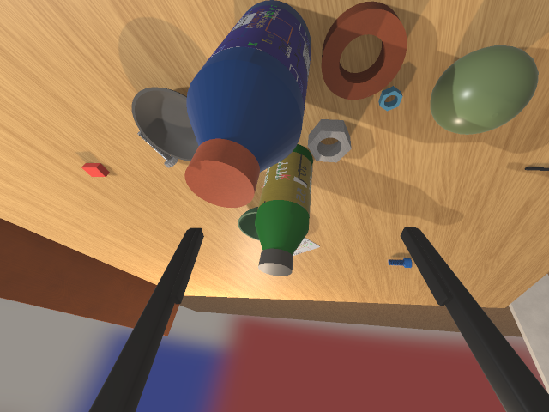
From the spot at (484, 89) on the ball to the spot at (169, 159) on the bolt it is 12.2 inches.
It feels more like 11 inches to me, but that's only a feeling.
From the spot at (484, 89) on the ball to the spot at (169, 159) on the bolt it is 12.2 inches.
